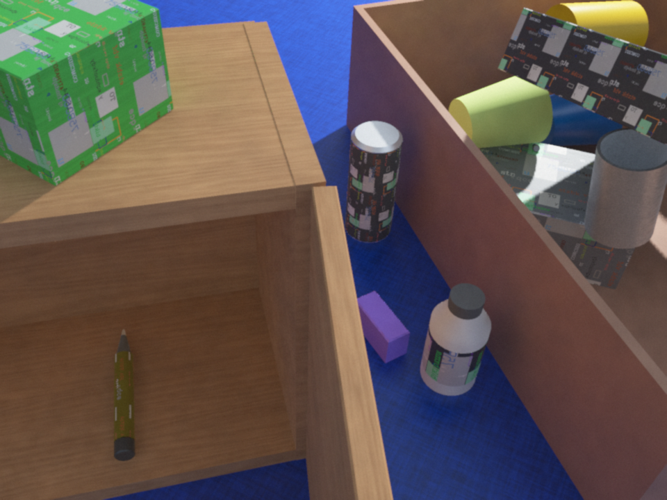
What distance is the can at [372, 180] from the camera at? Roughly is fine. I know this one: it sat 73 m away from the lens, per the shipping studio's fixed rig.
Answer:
73 m can't be right. It looks like about 73 cm.
